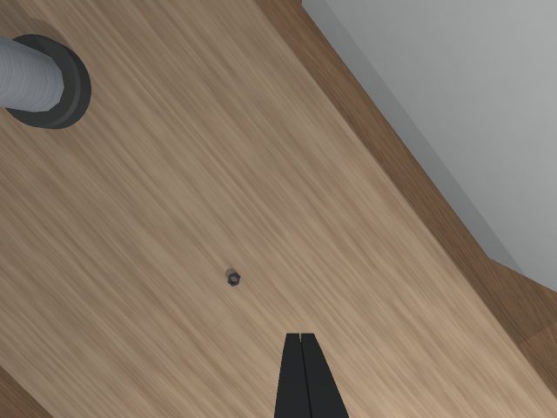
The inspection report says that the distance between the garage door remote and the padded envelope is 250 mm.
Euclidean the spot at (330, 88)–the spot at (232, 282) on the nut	1007 mm
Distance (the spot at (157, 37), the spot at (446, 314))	438 mm
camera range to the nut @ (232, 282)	355 mm
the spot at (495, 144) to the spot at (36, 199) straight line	845 mm
